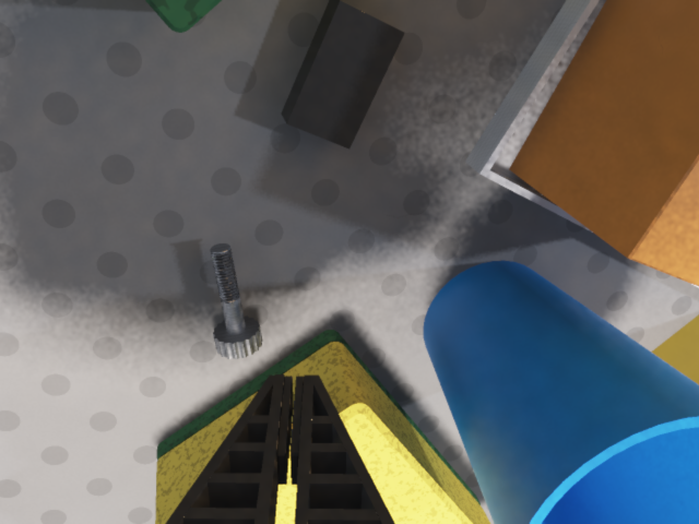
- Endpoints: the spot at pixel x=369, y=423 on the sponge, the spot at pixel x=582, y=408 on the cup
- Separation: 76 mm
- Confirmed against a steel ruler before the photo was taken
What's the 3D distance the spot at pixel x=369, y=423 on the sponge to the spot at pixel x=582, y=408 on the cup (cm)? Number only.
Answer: 7.6
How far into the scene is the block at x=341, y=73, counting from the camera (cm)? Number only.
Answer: 20.7
